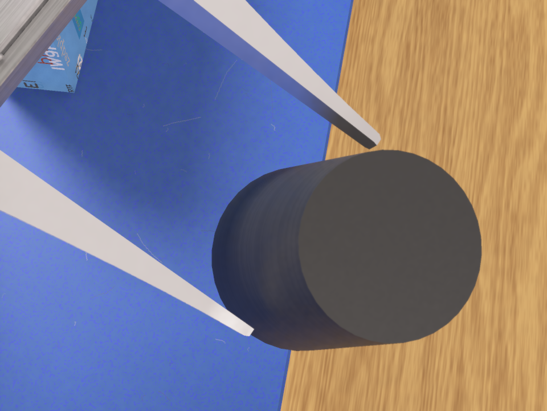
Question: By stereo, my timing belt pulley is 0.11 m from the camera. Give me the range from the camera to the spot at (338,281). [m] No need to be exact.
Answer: 0.21 m

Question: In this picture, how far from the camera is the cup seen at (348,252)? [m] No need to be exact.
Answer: 0.21 m

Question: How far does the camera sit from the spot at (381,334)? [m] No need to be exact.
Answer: 0.21 m

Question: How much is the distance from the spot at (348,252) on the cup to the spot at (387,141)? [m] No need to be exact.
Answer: 1.44 m

